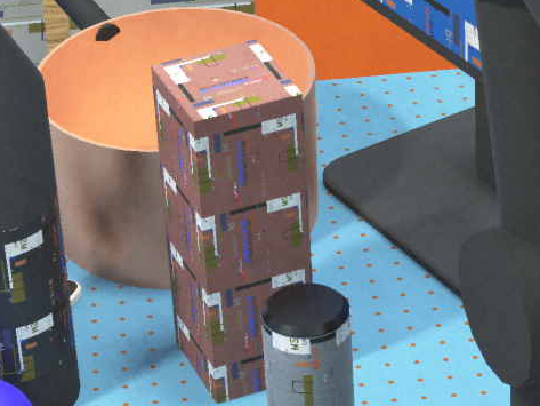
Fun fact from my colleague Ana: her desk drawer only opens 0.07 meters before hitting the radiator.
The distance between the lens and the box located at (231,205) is 1.57 meters.
